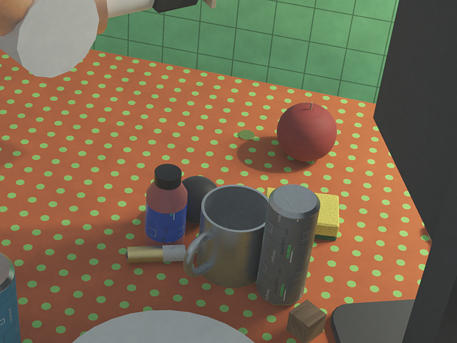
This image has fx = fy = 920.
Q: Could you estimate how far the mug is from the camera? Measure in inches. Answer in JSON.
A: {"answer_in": 38.5}
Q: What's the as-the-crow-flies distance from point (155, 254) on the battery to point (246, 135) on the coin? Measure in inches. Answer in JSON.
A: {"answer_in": 10.8}
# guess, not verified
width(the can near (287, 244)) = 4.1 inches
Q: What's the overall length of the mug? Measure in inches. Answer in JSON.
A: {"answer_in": 4.4}
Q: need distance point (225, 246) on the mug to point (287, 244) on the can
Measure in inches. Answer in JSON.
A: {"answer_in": 2.9}
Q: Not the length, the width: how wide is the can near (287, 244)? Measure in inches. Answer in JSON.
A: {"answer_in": 2}
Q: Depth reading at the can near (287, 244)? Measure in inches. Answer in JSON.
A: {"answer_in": 37}
